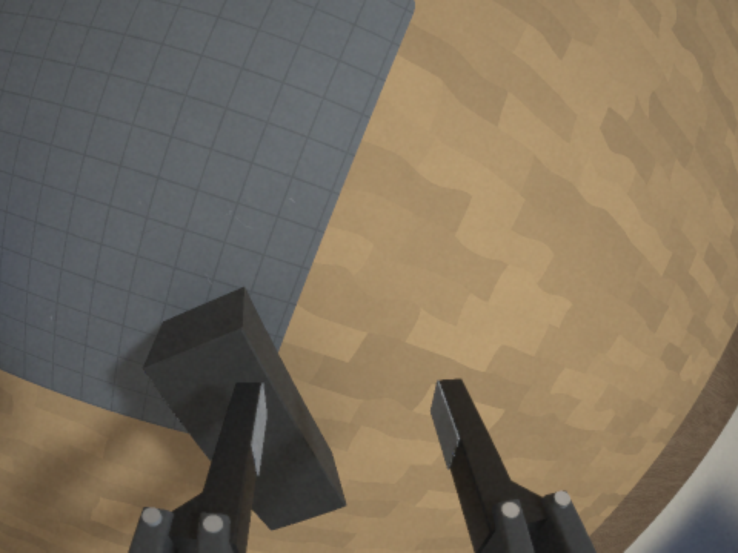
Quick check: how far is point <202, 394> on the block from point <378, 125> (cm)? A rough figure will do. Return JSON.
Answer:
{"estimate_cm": 13}
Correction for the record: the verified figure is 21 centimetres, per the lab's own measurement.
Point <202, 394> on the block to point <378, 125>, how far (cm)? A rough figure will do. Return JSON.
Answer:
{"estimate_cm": 21}
